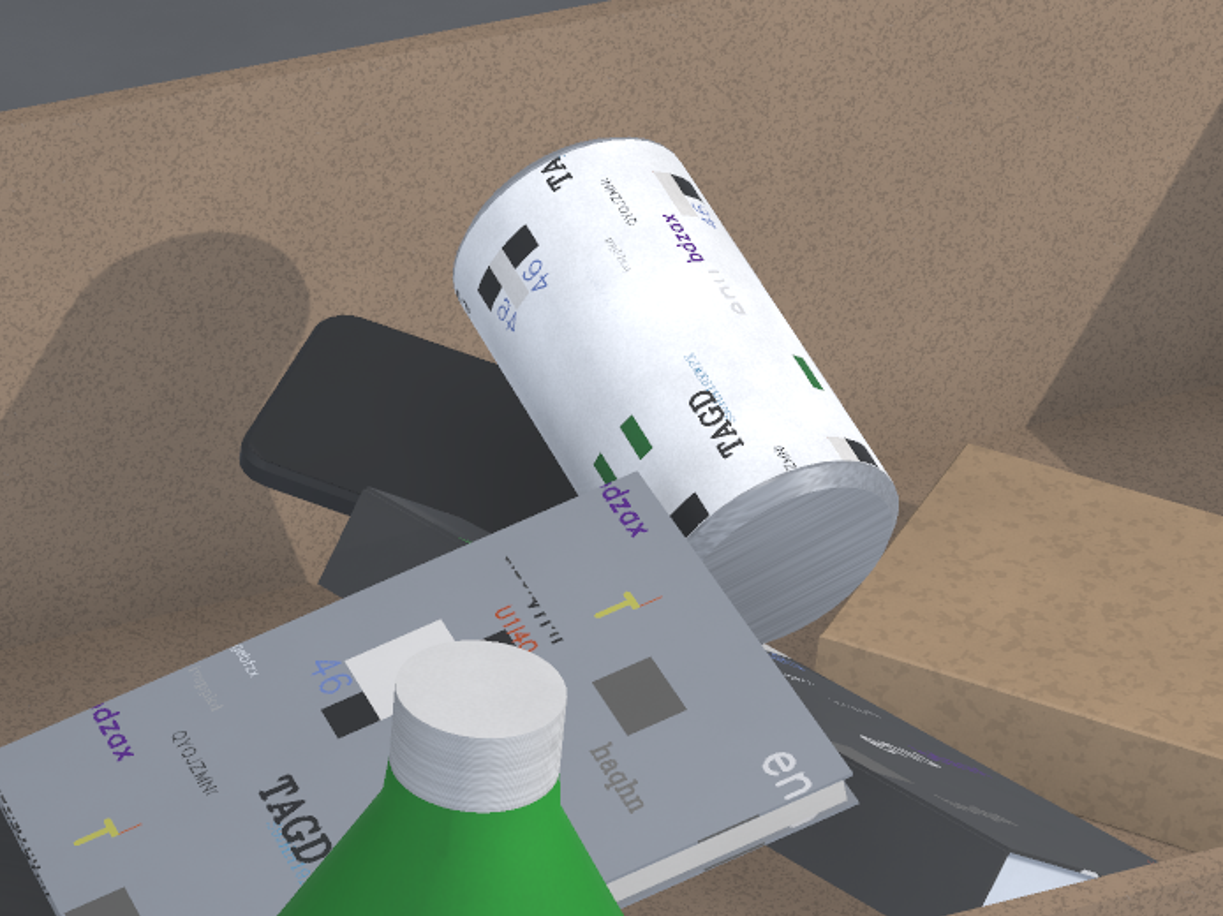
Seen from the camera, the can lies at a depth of 127 cm.
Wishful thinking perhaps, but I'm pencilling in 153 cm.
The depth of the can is 127 cm.
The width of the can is 6 cm.
